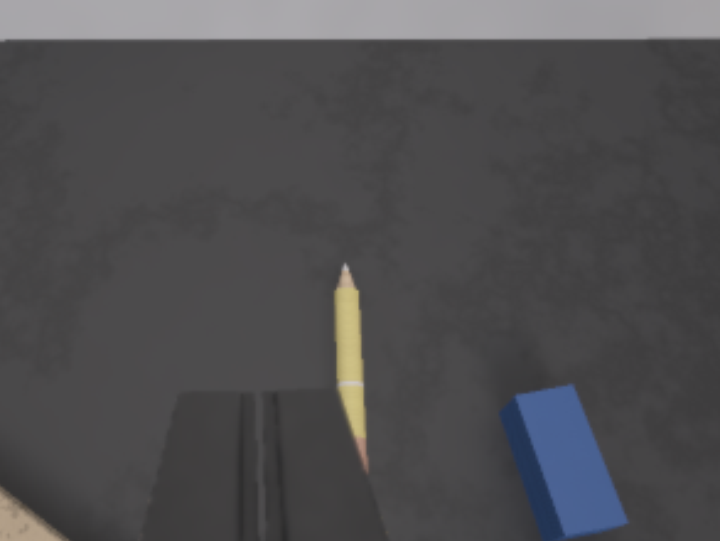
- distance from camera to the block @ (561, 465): 278 millimetres.
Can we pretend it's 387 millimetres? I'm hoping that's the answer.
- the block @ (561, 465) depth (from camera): 278 millimetres.
